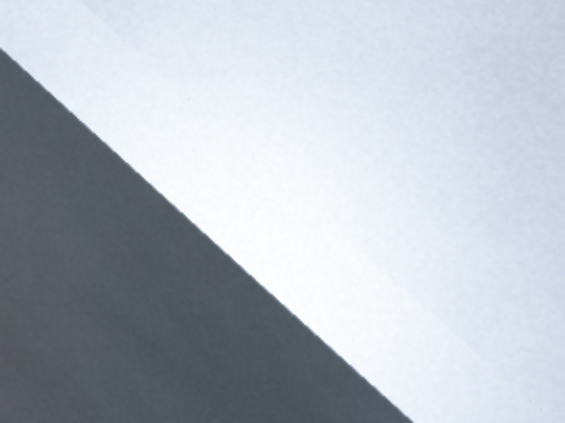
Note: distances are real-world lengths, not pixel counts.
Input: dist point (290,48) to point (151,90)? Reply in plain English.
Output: They're about 1.7 cm apart.
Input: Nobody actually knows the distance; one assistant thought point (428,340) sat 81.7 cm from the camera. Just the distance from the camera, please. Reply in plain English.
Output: It's 30.3 cm away.
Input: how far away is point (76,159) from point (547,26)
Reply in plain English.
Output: That's roughly 5.7 cm.
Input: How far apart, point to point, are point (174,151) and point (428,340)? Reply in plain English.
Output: About 3.7 cm.
